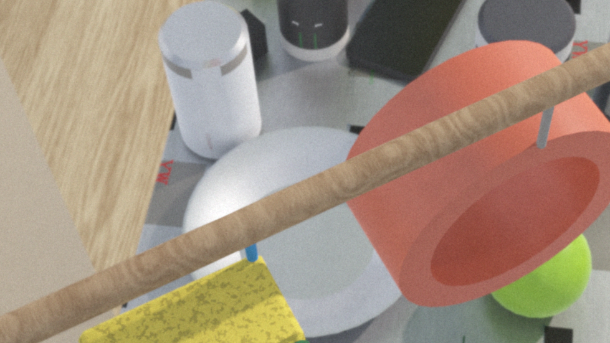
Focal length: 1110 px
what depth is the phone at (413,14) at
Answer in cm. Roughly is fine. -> 97
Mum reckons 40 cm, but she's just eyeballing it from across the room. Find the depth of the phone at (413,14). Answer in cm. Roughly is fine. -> 97
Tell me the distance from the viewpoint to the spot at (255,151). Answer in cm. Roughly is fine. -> 88
